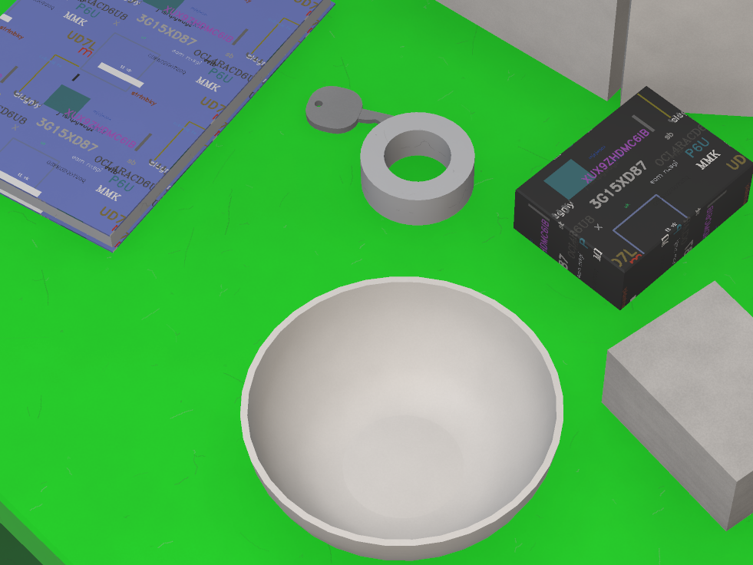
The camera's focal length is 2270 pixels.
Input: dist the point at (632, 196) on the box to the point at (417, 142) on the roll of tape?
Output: 11.4 centimeters.
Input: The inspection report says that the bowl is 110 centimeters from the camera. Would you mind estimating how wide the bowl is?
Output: 14.7 centimeters.
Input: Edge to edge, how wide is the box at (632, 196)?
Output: 10.5 centimeters.
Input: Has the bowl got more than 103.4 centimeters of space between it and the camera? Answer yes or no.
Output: Yes.
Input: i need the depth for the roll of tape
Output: 119.3 centimeters.
